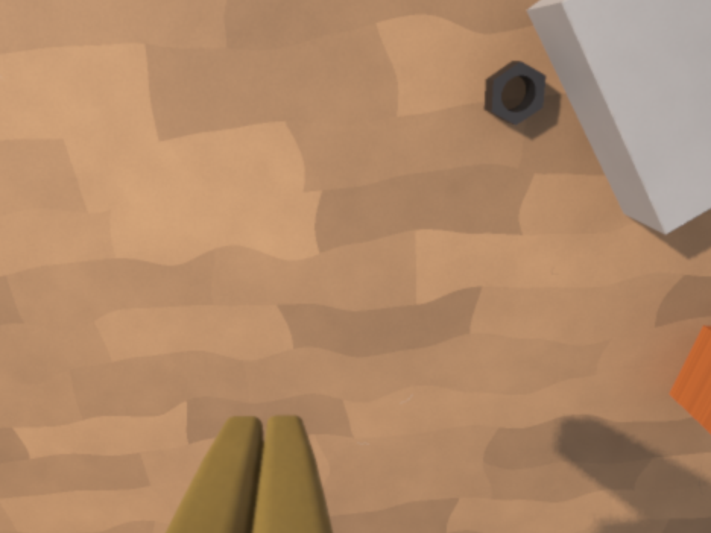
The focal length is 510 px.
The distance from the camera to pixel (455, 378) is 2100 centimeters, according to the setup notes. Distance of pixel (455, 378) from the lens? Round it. It looks closer to 21 centimeters, so I'd double-check that 2100 centimeters.
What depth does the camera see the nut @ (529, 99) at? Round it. approximately 17 centimeters
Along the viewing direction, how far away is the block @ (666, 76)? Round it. approximately 15 centimeters
